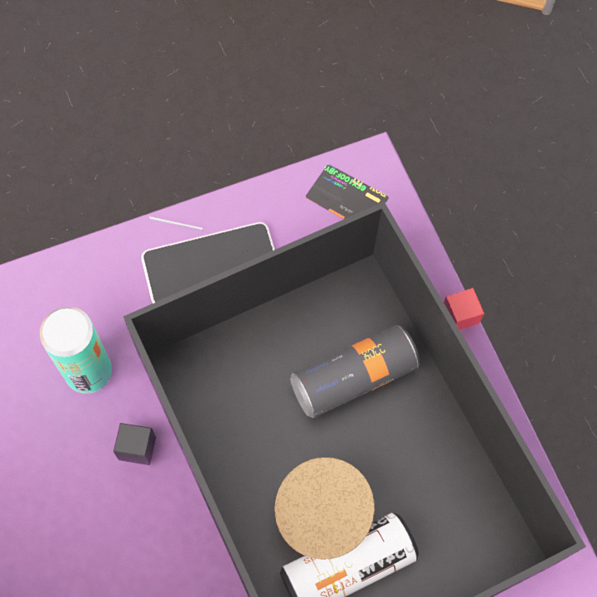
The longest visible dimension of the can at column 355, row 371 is 5.5 in.
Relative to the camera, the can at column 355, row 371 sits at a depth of 43.3 in.
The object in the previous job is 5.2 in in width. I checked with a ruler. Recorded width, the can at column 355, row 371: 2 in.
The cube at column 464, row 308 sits 44.3 in from the camera.
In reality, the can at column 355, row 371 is 2 in wide.
